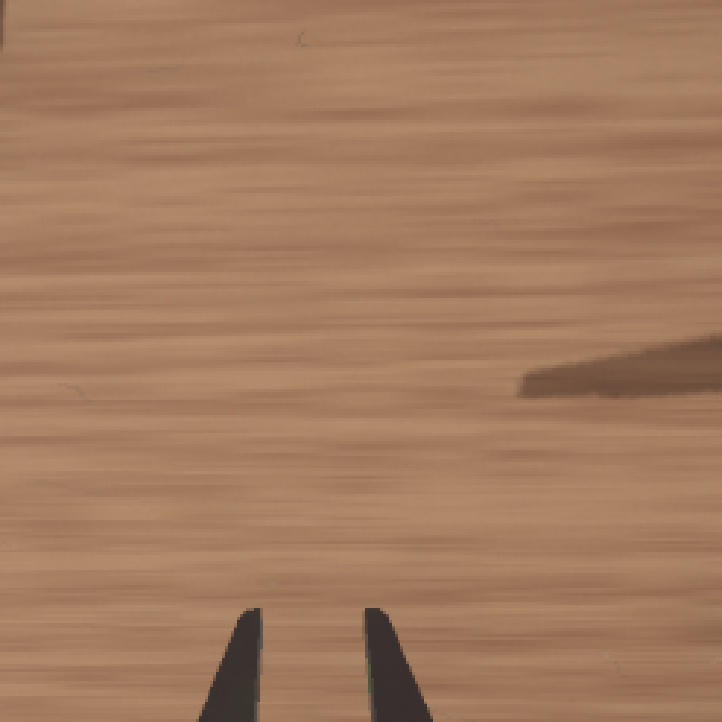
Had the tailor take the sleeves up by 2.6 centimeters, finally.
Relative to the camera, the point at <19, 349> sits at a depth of 12.1 centimeters.
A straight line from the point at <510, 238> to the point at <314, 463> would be 4.9 centimeters long.
